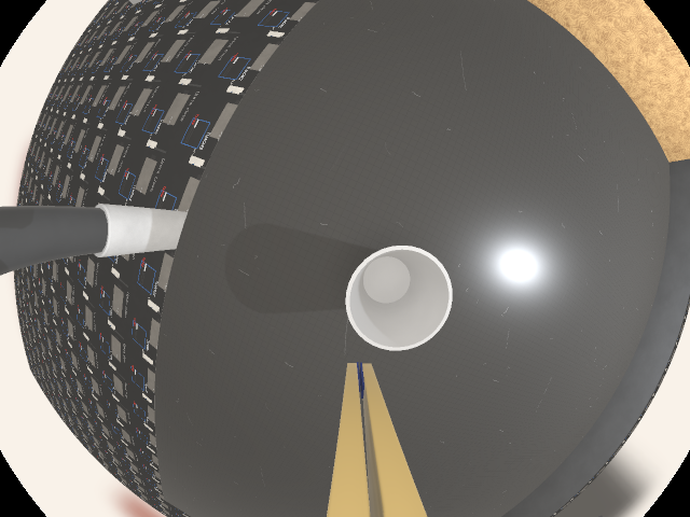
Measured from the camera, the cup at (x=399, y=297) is 26.1 cm away.
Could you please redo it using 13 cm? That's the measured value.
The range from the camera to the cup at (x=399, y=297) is 13 cm.
